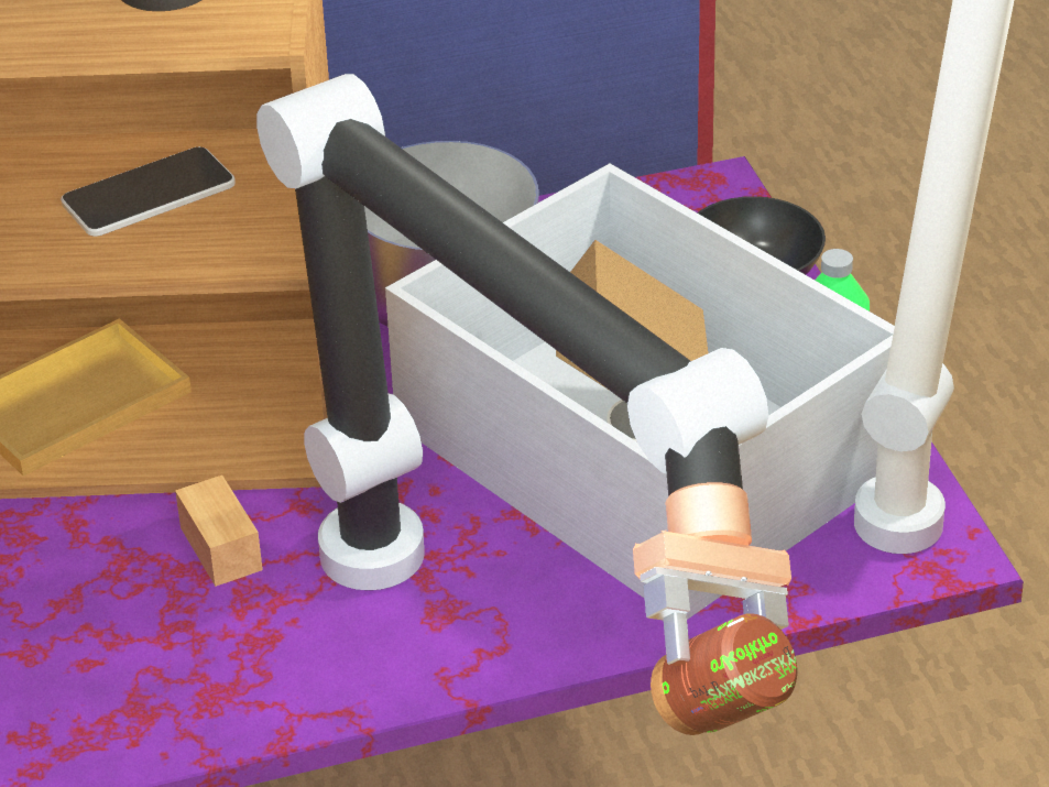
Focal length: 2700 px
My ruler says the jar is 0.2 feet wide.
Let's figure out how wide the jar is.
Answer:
0.2 feet
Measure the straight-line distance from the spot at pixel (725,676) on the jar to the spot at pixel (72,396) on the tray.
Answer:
roughly 2.8 feet
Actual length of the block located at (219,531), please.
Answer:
roughly 0.3 feet
